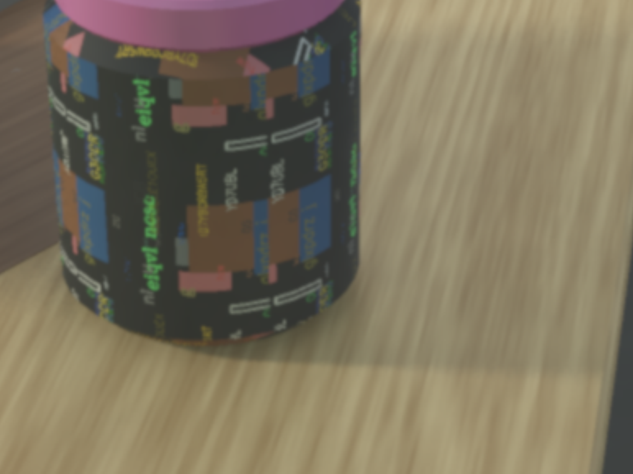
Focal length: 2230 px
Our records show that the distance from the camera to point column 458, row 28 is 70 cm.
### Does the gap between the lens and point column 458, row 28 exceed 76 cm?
Nope

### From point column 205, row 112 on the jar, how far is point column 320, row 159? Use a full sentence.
The distance from point column 205, row 112 on the jar to point column 320, row 159 is 4 cm.

